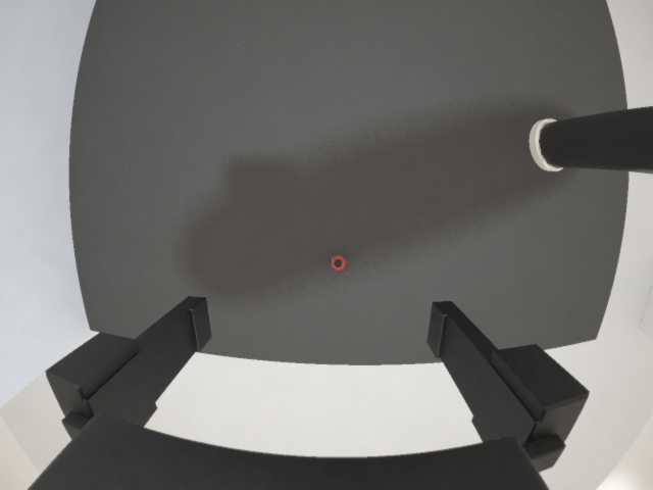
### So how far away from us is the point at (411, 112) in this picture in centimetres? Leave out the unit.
38.3

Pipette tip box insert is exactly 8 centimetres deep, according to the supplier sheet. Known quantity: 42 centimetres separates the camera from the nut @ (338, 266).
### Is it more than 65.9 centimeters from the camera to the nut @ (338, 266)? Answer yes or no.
no

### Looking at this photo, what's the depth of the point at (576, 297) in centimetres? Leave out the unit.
44.3

